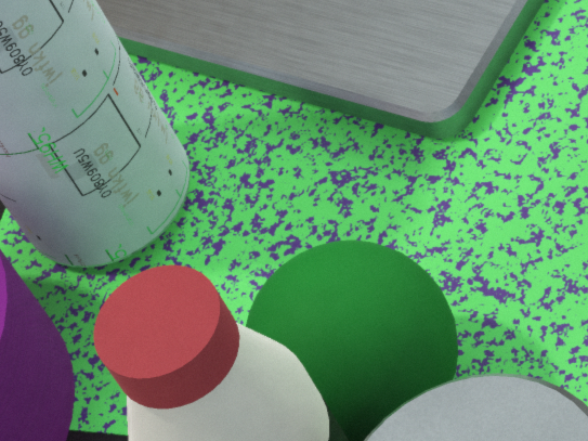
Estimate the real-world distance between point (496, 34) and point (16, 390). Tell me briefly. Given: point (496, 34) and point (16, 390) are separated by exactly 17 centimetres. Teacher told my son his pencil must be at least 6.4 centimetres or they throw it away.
The segment joining point (496, 34) and point (16, 390) has a length of 17 centimetres.
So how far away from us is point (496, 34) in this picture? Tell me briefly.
The z-distance from the camera to point (496, 34) is 77.9 centimetres.
